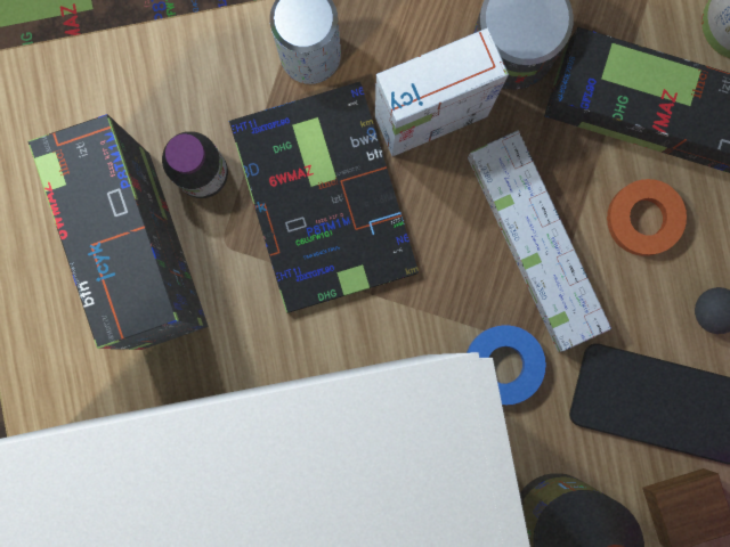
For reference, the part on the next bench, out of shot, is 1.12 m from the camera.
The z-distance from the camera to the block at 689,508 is 1.14 m.
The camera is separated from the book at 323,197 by 1.19 m.
